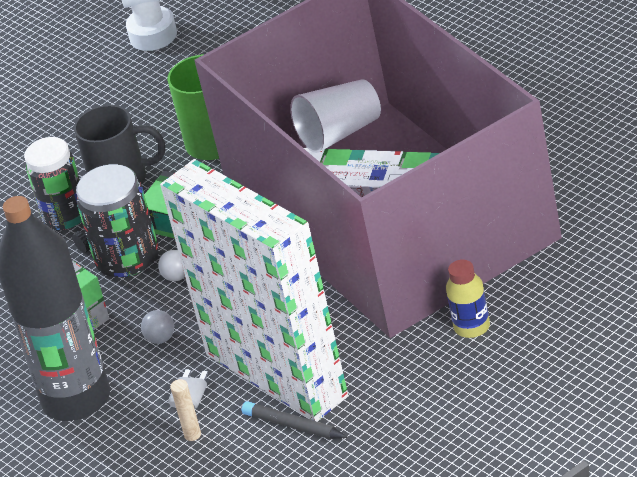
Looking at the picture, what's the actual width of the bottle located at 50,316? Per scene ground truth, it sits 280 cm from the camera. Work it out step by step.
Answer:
Distance from the camera = 280.0 cm (your figure)
Endpoints: (13, 318), (82, 296)
Span in the image = sqrt((82 - 13)^2 + (318 - 296)^2) = 72 px
Focal length ≈ 2880 px
True span = distance from the camera * span in the image / focal length = 280.0 * 72 / 2880 = 7.0 cm
